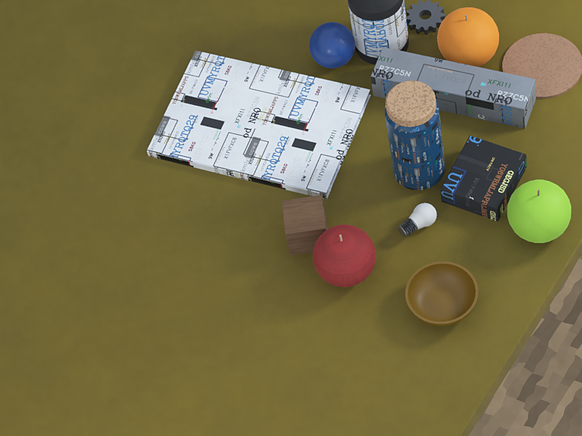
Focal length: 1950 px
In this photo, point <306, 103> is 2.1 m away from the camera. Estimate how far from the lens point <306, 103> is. That's 2.1 m.
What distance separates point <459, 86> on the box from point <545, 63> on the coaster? Straight line: 0.11 m.
